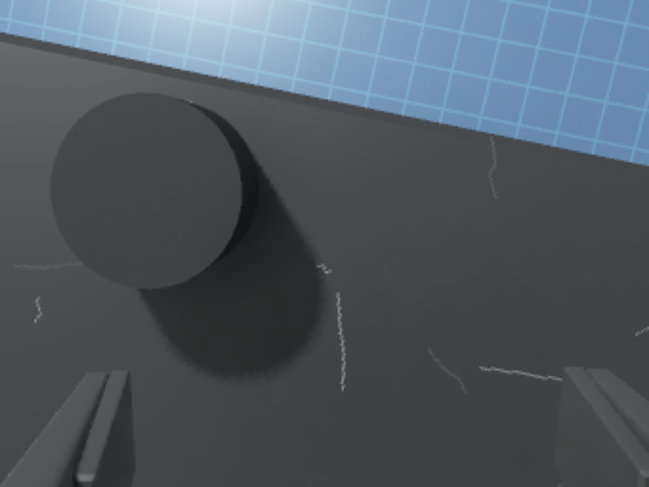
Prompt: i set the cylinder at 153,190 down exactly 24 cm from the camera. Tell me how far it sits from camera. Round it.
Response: The stated value is 24 cm.

